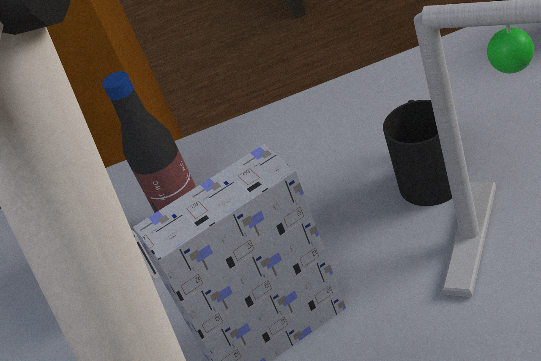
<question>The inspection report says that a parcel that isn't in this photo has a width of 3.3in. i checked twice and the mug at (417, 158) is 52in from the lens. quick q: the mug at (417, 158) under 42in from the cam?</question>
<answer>no</answer>
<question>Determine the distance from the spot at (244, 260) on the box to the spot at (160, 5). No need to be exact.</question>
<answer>149in</answer>
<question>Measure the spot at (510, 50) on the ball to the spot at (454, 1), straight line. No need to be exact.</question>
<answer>120in</answer>
